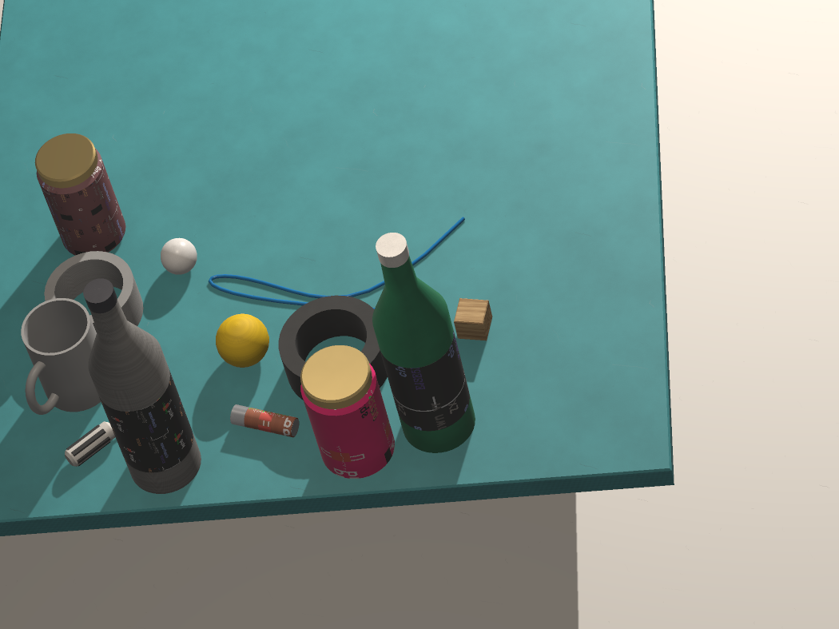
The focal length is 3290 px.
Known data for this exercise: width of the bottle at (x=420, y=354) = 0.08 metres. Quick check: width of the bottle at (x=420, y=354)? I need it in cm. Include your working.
True size = 8.0 cm (from the question)
There's nothing to calculate: the width is 8.0 cm.
